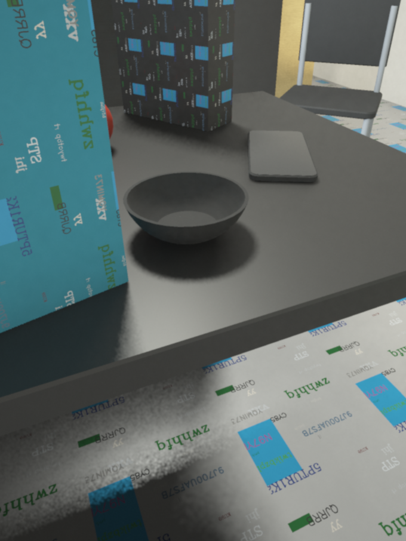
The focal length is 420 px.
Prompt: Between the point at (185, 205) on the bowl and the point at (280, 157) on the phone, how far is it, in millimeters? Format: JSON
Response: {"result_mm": 163}

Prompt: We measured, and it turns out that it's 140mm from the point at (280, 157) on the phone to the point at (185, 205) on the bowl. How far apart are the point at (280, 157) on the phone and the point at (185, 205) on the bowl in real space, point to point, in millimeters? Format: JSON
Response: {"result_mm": 140}

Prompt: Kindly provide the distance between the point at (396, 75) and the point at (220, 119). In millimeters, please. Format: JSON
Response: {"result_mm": 3106}

